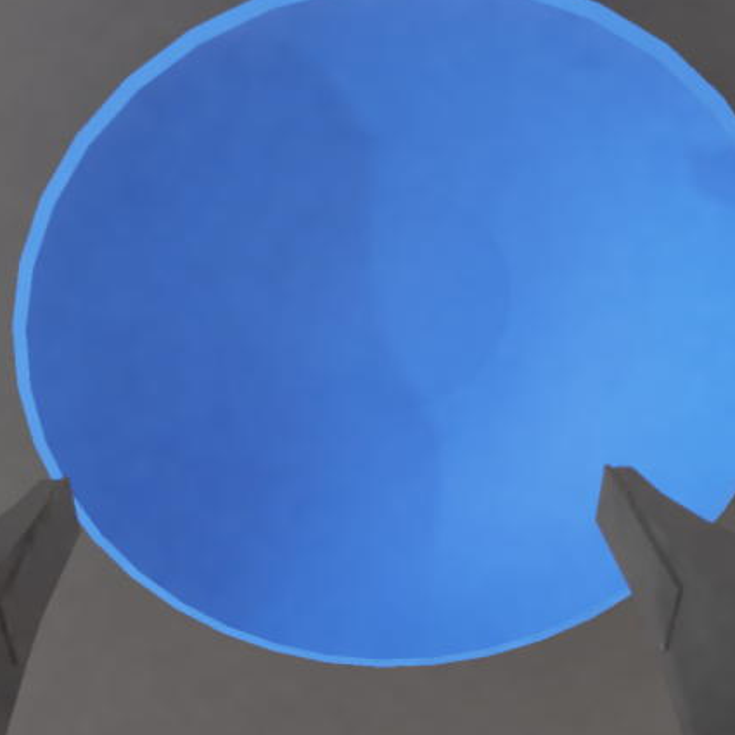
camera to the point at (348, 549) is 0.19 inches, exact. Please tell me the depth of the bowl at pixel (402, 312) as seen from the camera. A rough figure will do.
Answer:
It's 9 inches away.
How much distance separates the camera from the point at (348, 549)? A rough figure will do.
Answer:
It looks closer to 10 inches, so I'd double-check that 0.19 inches.
